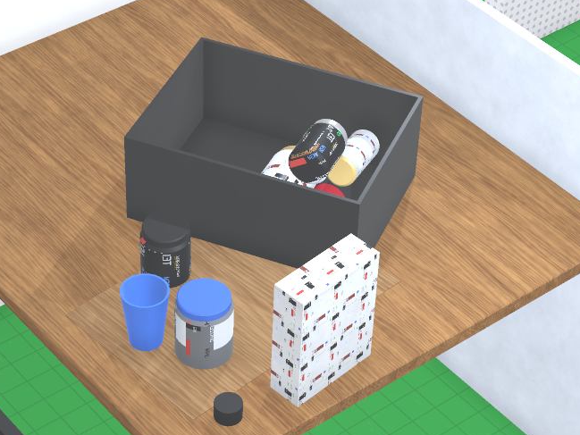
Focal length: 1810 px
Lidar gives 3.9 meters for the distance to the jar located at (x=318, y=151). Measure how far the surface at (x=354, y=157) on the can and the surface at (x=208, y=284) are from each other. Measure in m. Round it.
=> around 0.5 meters
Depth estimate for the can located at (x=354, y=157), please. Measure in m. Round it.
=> around 4 meters
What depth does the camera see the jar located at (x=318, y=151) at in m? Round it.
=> 3.9 meters
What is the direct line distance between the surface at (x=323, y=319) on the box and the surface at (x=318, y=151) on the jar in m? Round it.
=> around 0.5 meters
